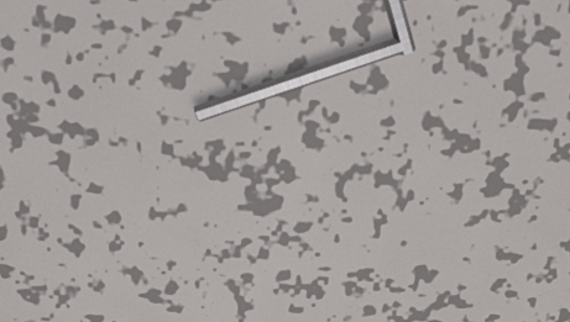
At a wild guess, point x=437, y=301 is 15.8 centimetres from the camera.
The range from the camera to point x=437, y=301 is 20.6 centimetres.
